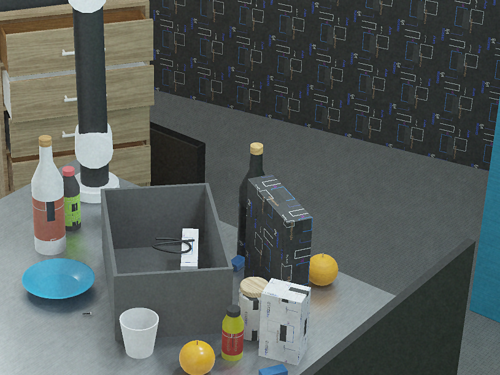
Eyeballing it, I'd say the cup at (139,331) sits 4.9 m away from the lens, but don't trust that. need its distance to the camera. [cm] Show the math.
Real span ≈ 7.2 cm
Edges: (122, 333), (156, 333)
Apparent span = 156 - 122 = 34 px
Focal length ≈ 1350 px
Distance = focal length * real span / apparent span = 1350 * 7.2 / 34 = 285.9 cm
